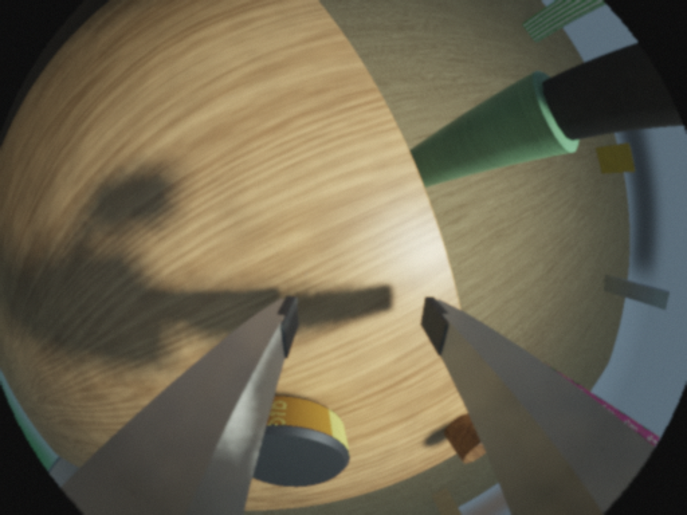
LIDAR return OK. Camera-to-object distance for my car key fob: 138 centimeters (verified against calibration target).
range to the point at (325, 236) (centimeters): 12
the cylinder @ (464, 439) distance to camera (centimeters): 13
